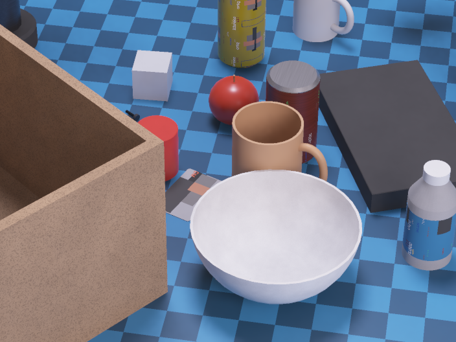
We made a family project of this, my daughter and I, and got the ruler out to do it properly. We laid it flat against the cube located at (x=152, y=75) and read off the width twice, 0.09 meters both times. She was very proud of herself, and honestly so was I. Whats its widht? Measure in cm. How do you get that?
Physical span = 9.0 cm (from the question)
There's nothing to calculate: the width is 9.0 cm.
